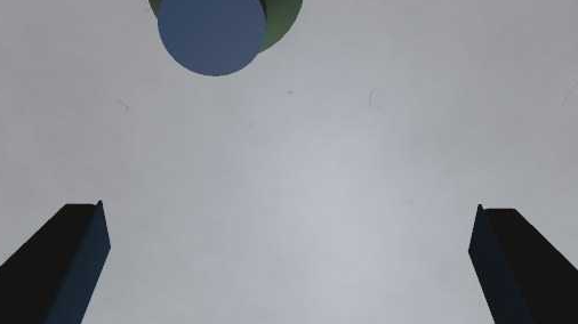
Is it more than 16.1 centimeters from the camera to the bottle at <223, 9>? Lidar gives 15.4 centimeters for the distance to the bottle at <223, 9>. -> no
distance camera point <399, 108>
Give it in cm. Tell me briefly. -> Depth: 31.9 centimeters.
